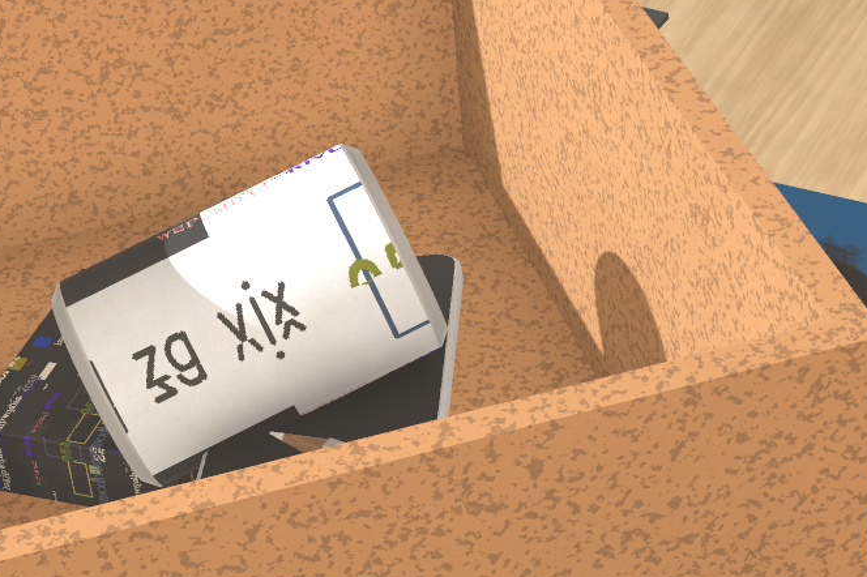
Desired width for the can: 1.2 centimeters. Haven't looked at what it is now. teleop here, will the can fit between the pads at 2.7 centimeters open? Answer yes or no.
no
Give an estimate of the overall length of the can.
11 centimeters
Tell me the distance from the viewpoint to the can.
76.3 centimeters
